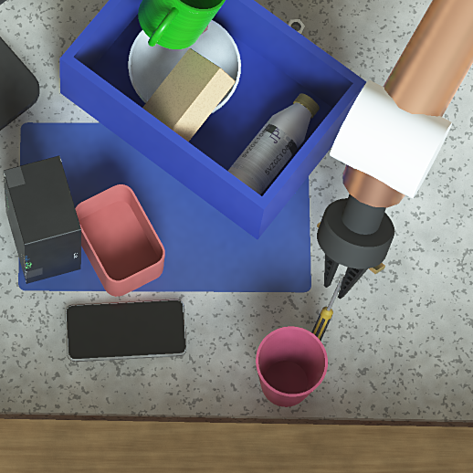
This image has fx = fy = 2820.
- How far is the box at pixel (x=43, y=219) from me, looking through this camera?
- roughly 10.5 ft
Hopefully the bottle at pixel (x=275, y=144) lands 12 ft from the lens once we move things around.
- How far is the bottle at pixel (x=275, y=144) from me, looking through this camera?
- roughly 11 ft
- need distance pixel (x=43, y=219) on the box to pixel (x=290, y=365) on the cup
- roughly 1.2 ft
